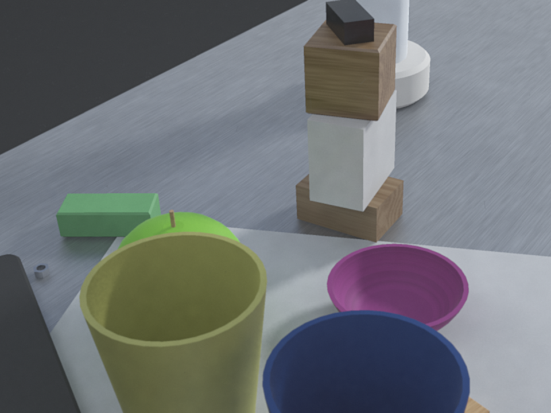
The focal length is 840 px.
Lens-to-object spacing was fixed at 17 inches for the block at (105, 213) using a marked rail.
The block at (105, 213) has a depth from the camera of 17 inches.
